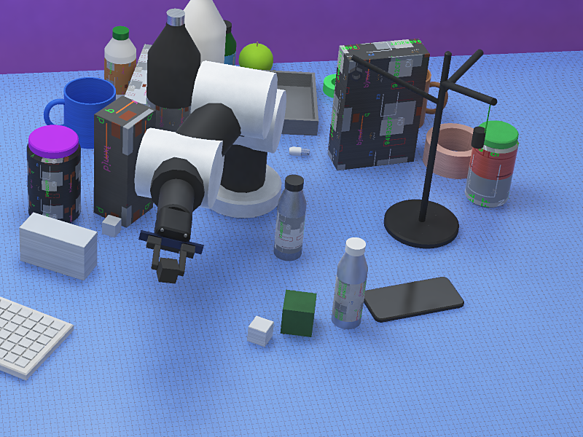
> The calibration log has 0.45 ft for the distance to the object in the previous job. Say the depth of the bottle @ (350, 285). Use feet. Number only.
7.7
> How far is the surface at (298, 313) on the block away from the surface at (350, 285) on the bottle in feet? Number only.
0.3
